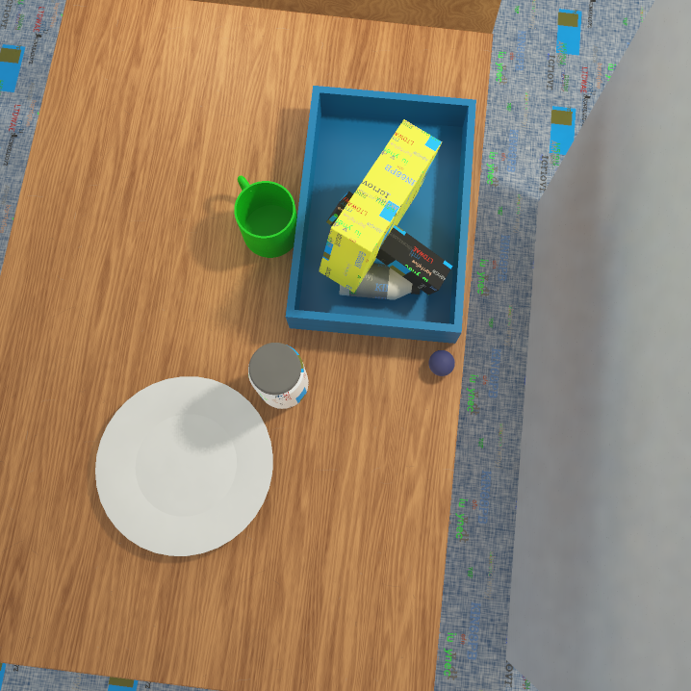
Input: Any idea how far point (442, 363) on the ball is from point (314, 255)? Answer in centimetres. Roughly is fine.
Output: about 27 cm
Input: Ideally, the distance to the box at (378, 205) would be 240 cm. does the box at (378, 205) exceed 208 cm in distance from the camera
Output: nope
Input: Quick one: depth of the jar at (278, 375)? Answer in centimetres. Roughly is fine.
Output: about 111 cm
